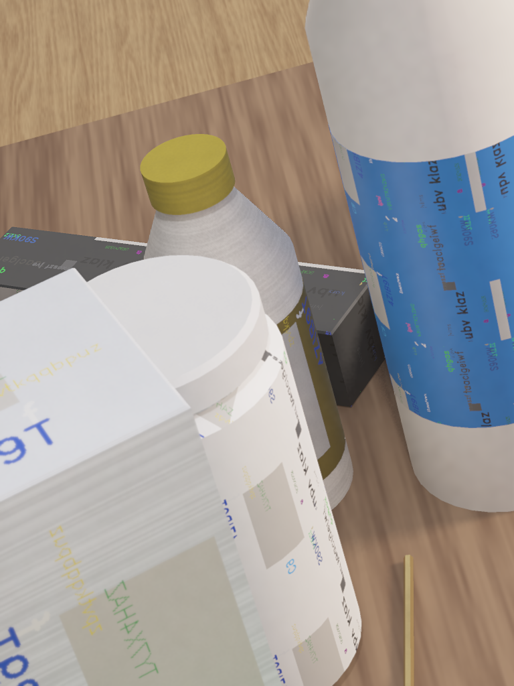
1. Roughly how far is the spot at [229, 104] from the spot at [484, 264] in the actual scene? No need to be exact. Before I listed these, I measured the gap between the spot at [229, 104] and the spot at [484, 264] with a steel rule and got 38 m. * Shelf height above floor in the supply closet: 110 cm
That 38 m doesn't fit this picture. I'd estimate 38 cm.
